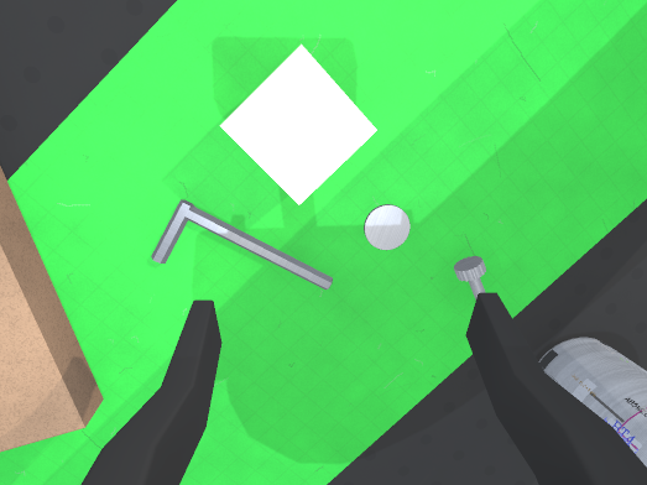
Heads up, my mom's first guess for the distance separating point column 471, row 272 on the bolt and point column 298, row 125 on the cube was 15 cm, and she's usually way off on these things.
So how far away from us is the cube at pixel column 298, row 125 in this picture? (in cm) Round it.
16 cm

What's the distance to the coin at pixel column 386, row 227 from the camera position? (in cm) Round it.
21 cm

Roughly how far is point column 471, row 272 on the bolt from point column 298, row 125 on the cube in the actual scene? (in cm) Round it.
11 cm

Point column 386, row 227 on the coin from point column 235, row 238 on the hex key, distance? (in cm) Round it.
7 cm

